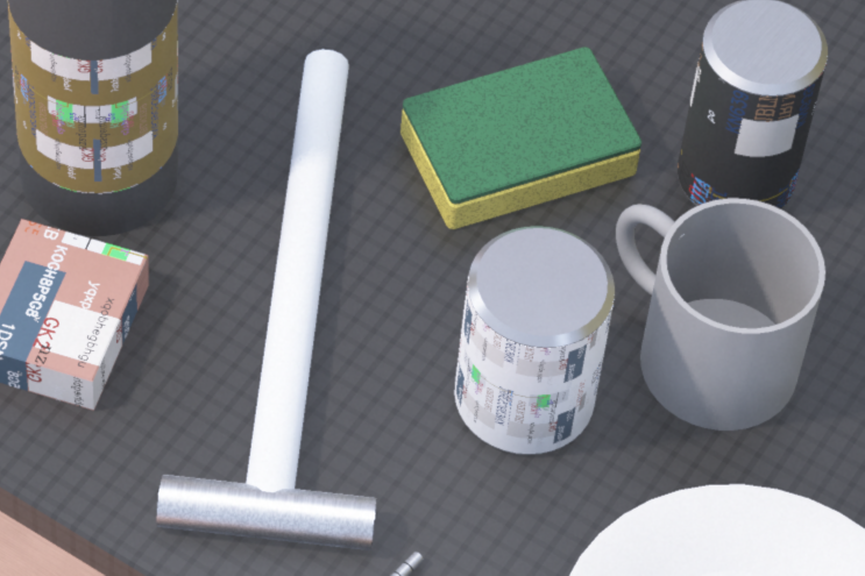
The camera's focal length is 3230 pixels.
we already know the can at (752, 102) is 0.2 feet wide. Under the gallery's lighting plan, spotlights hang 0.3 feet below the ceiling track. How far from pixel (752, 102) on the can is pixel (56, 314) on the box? It comes to 1.2 feet.
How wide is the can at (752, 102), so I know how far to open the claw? No need to estimate: it's 0.2 feet.
